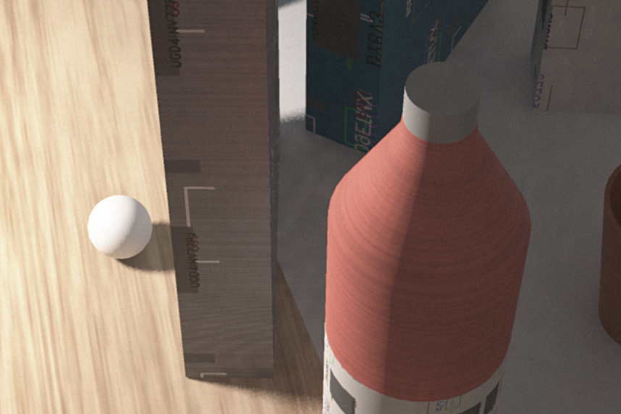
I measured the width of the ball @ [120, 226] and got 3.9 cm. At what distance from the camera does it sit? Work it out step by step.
Actual size = 3.9 cm (your figure)
Opposite edges: (88, 226), (151, 226)
Size in pixels = 151 - 88 = 63 px
Focal length ≈ 1450 px
Depth = focal length × actual size / size in pixels = 1450 × 3.9 / 63 = 89.8 cm
